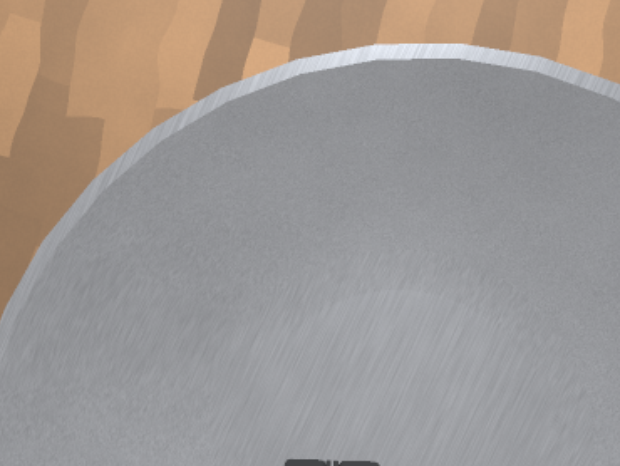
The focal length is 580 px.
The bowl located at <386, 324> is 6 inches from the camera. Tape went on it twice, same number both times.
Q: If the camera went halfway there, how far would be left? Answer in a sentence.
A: That comes to 3 inches.
